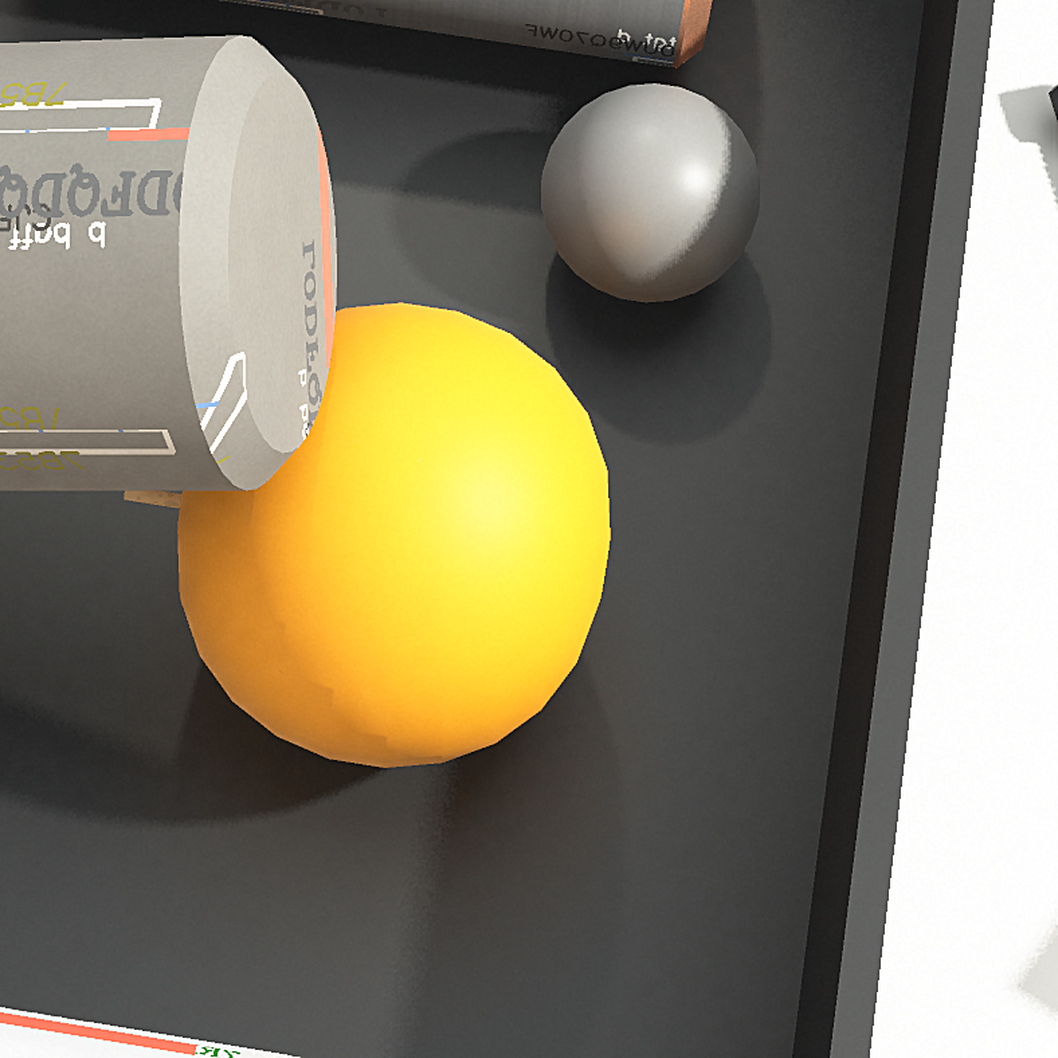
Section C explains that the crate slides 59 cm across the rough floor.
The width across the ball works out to 4 cm.
